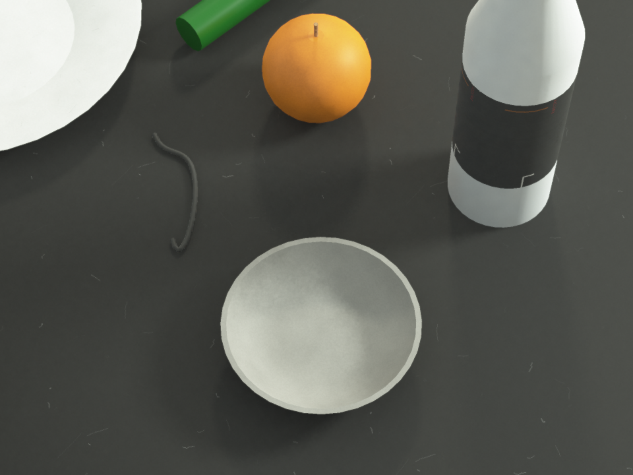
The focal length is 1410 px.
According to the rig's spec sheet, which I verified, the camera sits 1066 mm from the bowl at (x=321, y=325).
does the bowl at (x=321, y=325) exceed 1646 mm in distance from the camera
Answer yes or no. No
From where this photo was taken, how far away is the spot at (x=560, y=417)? Depth: 1030 mm.
